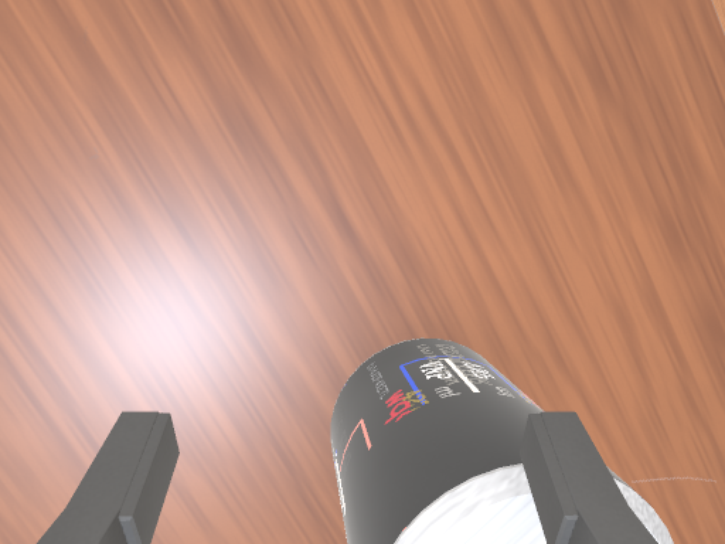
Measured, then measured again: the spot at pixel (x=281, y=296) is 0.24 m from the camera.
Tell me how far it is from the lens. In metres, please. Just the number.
0.24
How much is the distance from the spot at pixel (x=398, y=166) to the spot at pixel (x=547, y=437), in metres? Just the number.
0.145
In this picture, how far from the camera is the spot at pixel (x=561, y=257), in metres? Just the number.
0.254
